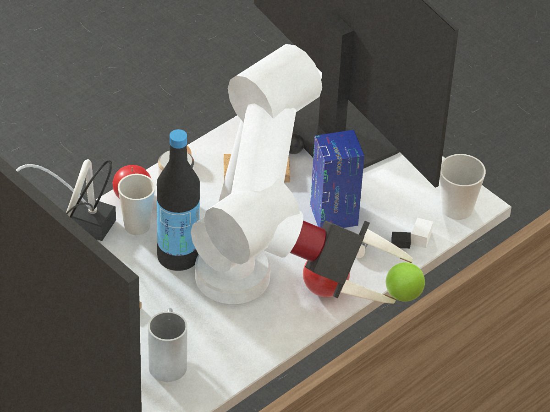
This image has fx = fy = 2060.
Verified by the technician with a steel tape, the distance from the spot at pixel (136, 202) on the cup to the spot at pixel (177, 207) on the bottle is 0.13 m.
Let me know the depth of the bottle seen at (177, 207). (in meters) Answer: 3.66 m
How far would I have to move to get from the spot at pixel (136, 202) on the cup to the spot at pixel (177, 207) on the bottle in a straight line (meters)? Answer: 0.13 m
